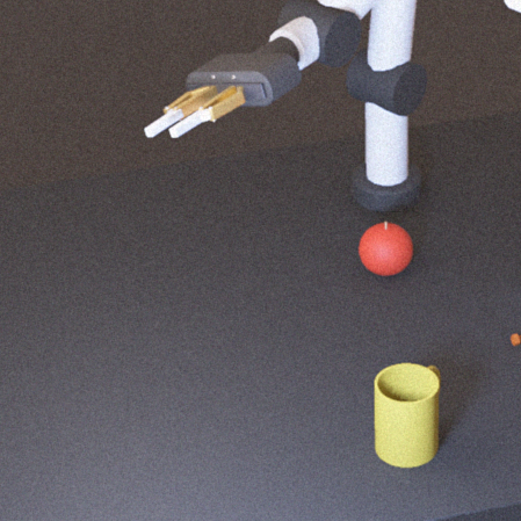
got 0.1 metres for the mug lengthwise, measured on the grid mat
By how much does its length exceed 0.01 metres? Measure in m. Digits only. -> 0.09
